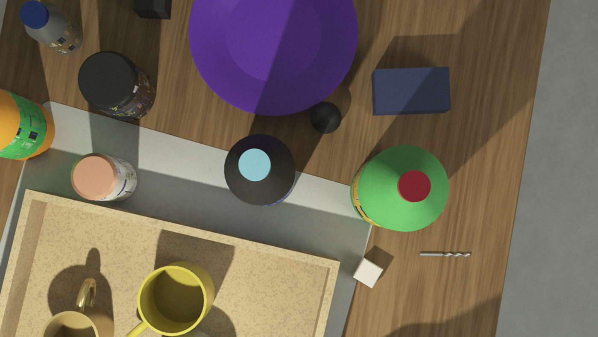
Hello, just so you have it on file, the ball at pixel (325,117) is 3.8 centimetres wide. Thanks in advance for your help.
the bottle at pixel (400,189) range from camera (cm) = 86.3
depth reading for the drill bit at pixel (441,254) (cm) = 116
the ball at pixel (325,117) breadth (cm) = 3.8
